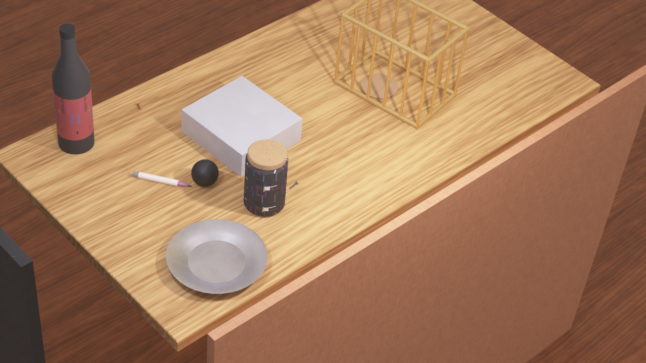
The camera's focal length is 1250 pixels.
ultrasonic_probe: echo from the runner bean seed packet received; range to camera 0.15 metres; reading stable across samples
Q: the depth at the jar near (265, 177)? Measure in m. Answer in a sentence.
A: I'd say 2.44 metres.
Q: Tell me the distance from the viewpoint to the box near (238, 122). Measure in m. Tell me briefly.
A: Estimated at 2.63 metres.
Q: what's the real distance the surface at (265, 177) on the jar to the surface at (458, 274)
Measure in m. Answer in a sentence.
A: I get 0.51 metres.
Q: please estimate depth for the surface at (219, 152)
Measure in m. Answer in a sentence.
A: It's about 2.62 metres away.
